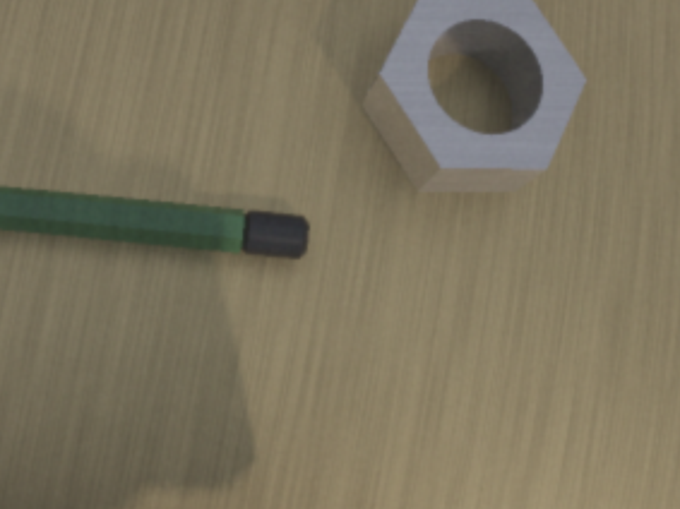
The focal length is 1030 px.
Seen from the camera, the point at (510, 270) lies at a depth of 7 inches.
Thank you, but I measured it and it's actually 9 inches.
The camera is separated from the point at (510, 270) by 9 inches.
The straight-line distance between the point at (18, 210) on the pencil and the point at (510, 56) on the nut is 4 inches.
